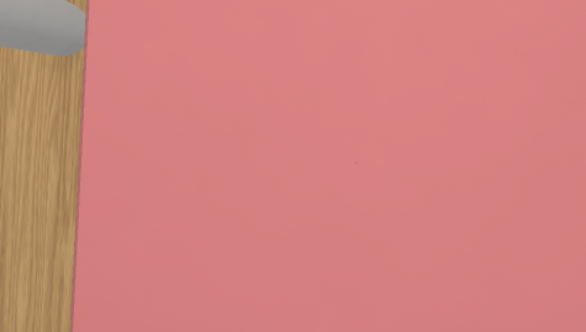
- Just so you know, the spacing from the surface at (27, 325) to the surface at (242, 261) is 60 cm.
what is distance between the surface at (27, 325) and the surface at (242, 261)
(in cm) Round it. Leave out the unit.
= 60
